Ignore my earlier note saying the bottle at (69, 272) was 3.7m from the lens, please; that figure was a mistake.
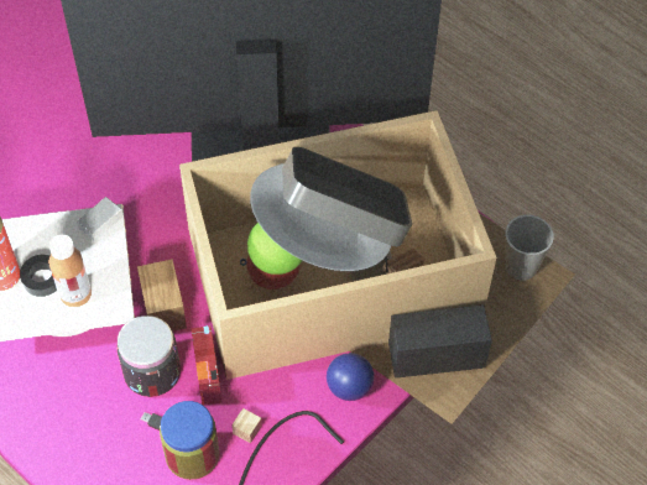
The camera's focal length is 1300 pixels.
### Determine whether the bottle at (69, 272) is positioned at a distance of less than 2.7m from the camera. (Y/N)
Y

